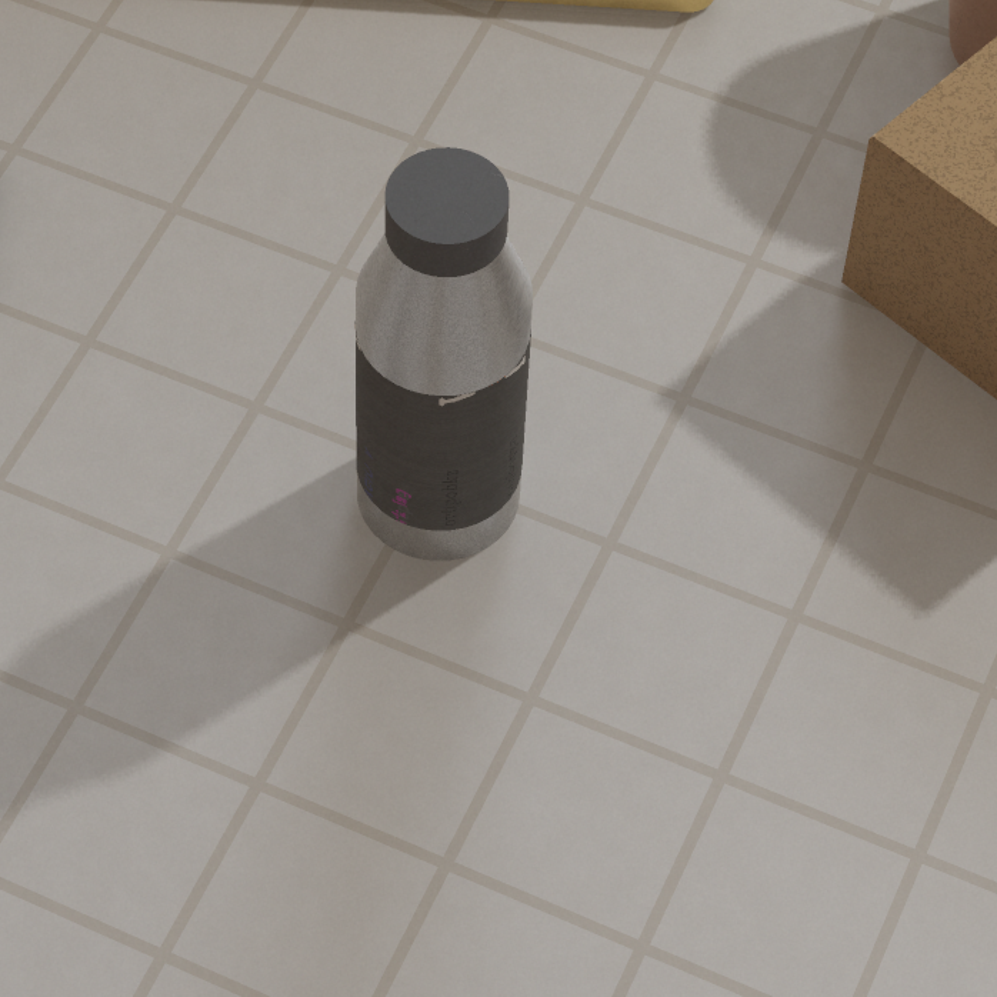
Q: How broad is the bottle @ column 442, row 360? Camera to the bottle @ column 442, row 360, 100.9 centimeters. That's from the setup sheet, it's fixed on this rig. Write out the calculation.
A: Depth ≈ 100.9 cm (your figure)
Edges: (356, 354), (529, 354)
Size in pixels = 529 - 356 = 173 px
Focal length ≈ 3230 px
True size = depth * size in pixels / focal length = 100.9 * 173 / 3230 = 5.4 cm
